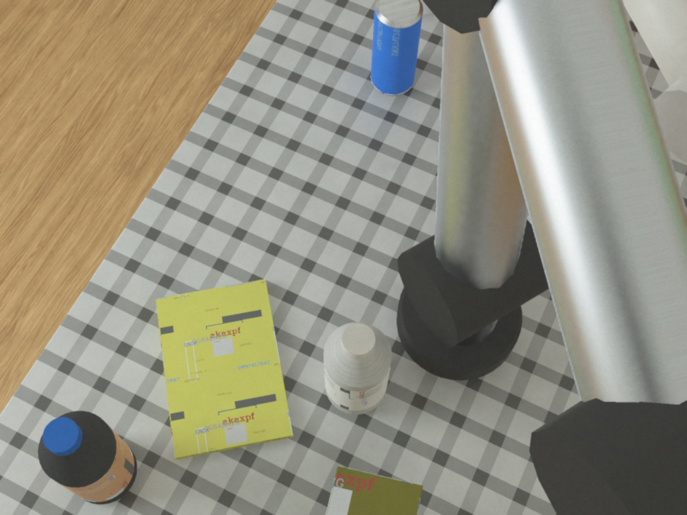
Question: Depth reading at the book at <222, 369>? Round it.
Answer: 92 centimeters

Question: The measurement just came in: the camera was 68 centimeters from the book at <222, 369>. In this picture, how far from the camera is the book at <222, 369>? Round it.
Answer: 68 centimeters

